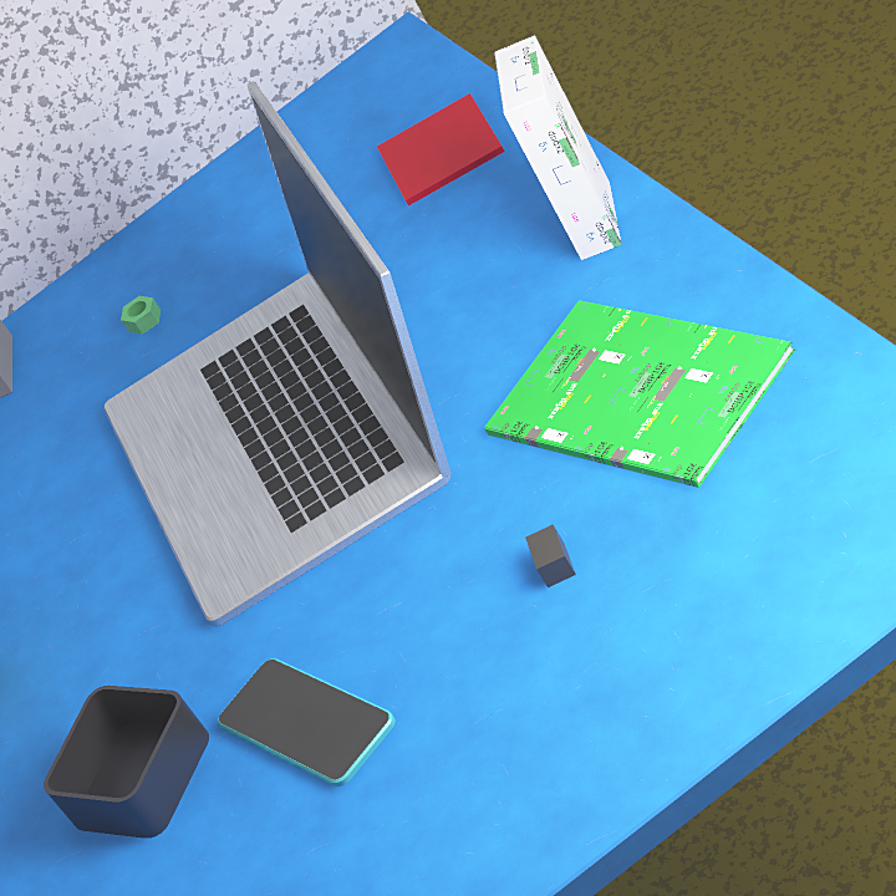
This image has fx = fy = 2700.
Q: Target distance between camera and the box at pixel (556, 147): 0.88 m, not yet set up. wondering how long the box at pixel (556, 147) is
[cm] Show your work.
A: Depth ~ 228.4 cm
Endpoints: (505, 48), (608, 249)
Apparent span = sqrt((608 - 505)**2 + (249 - 48)**2) = 226 px
Physical span = depth * apparent span / focal length = 228.4 * 226 / 2700 = 19.1 cm
